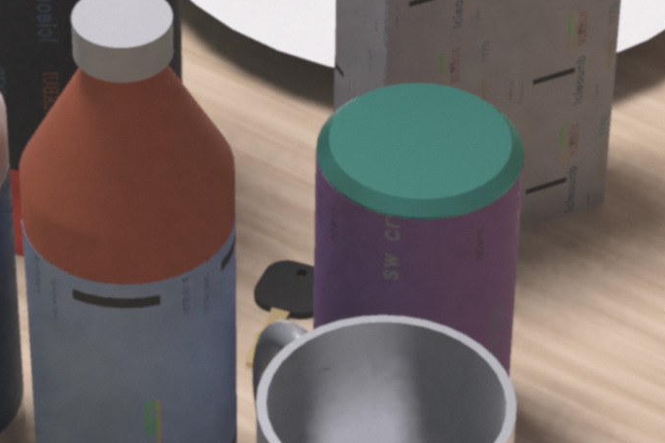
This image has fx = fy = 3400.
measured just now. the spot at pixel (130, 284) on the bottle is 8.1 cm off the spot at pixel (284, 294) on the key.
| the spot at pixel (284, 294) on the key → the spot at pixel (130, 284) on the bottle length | 8.1 cm. |
